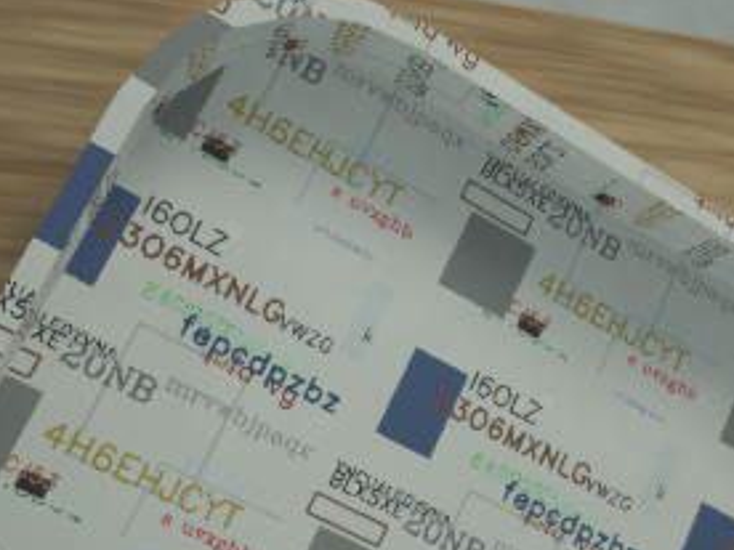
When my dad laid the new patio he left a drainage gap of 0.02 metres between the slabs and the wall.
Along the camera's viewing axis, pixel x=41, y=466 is 0.257 metres out.
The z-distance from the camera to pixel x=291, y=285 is 0.276 metres.
